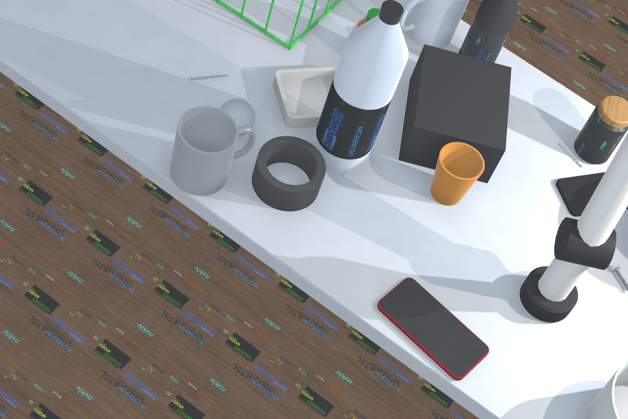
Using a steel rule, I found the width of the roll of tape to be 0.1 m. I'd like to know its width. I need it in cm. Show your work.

Actual size = 10.0 cm (given)
No estimate is needed, so the answer is 10.0 cm.
